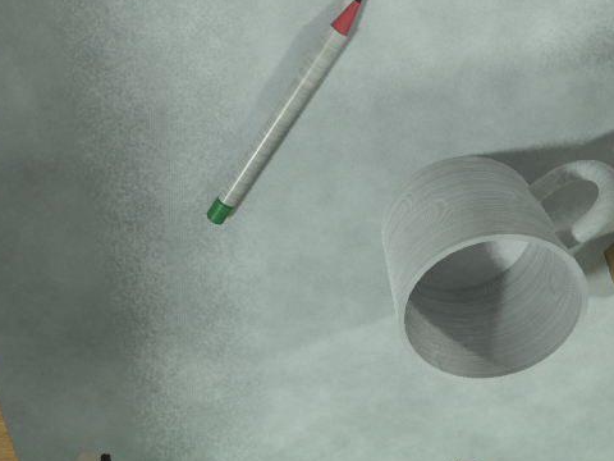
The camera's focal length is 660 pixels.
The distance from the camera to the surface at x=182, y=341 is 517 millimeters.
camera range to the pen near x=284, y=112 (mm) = 406
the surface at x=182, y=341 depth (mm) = 517
